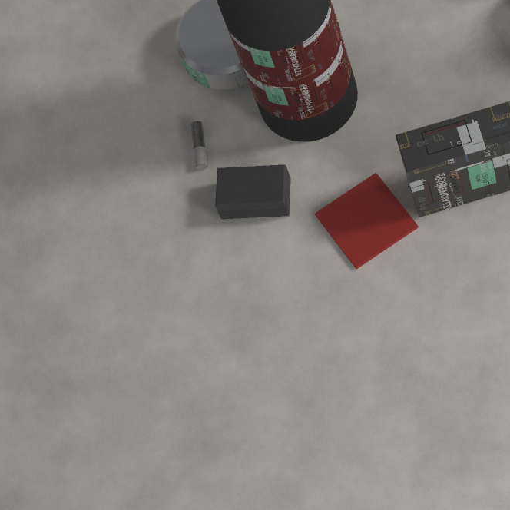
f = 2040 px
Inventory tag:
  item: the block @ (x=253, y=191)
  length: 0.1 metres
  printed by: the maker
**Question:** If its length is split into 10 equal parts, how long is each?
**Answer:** It works out to 0.01 metres.

